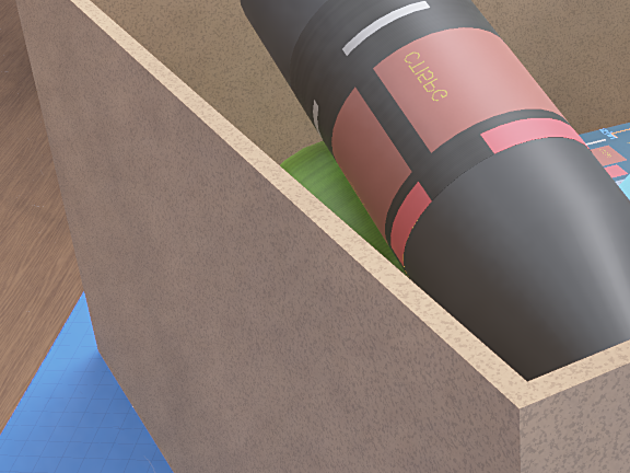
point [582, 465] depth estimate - 180 mm.
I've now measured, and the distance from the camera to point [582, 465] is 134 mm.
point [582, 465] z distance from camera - 134 mm.
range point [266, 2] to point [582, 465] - 169 mm.
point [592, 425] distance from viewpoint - 132 mm.
